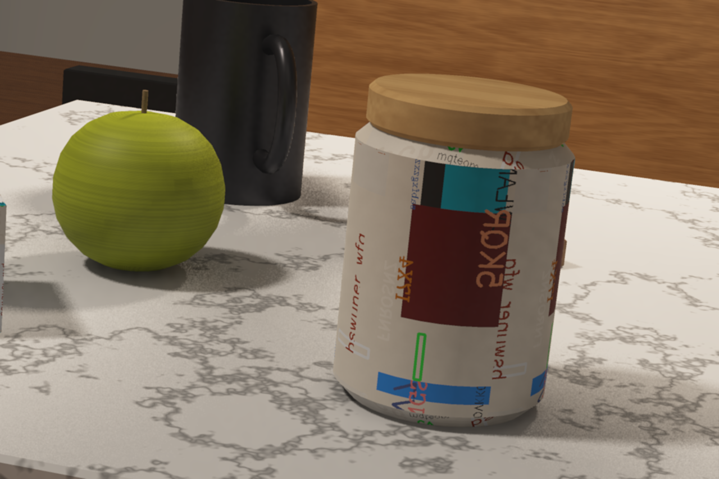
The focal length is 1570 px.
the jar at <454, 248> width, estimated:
78 mm
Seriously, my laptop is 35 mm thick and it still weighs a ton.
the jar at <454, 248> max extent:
131 mm
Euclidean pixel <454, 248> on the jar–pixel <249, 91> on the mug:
329 mm
